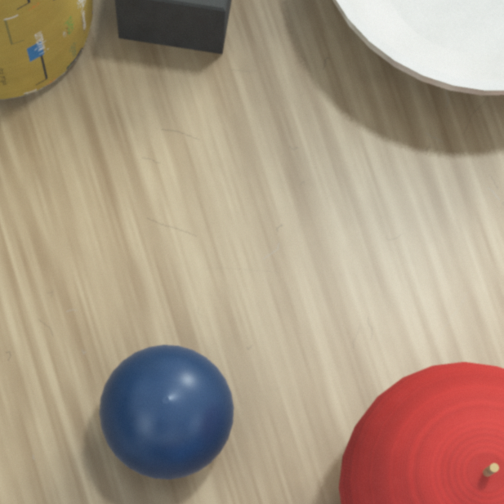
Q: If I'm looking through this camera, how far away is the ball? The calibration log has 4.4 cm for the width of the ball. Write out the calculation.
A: Actual size = 4.4 cm (from the question)
Edge pixels: (100, 412), (233, 412)
Size in pixels = 233 - 100 = 133 px
Focal length ≈ 1530 px
Distance = focal length * actual size / size in pixels = 1530 * 4.4 / 133 = 50.6 cm
